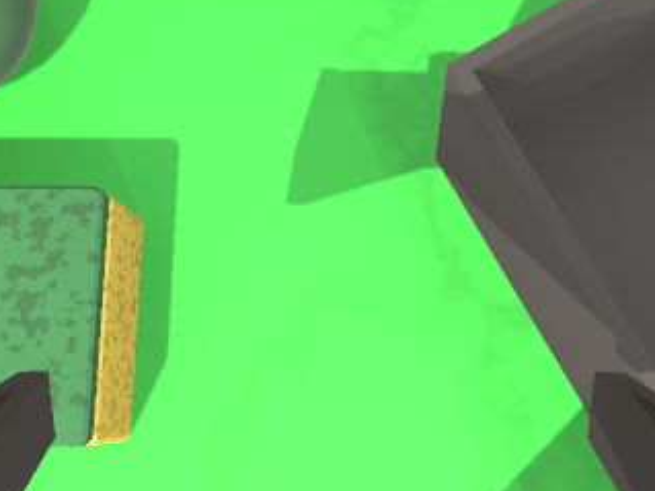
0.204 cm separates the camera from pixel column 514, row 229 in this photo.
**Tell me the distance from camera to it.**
Roughly 0.204 m. The 0.204 cm figure must have the wrong number or unit.

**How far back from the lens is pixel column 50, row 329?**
0.215 m

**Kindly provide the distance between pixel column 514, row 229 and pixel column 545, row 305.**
0.024 m

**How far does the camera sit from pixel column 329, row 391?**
0.243 m

